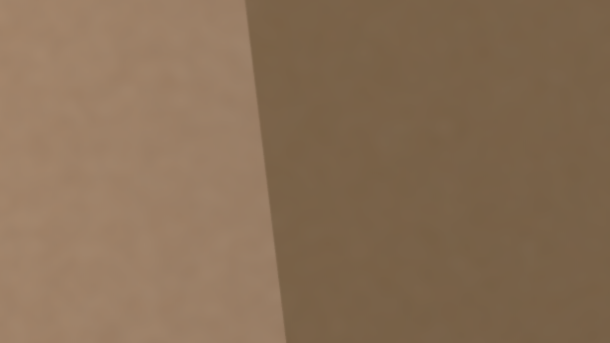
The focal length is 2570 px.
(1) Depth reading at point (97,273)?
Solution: 0.264m
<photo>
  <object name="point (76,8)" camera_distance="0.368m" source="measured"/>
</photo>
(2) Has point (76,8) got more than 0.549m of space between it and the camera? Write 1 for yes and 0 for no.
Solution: 0
